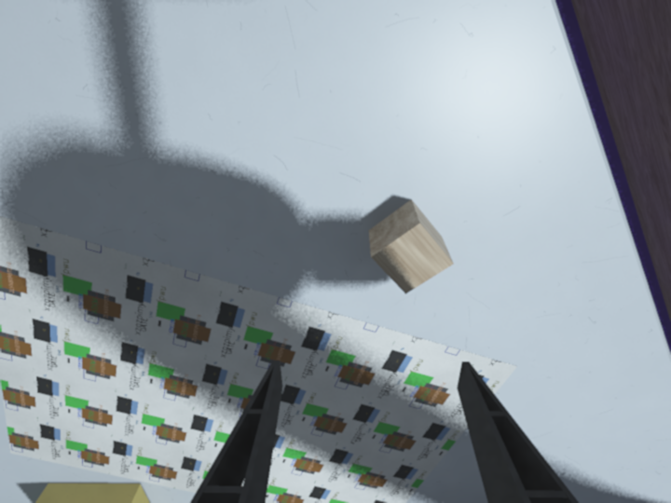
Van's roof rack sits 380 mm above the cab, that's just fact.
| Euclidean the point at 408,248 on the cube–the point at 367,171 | 39 mm |
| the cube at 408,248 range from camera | 163 mm |
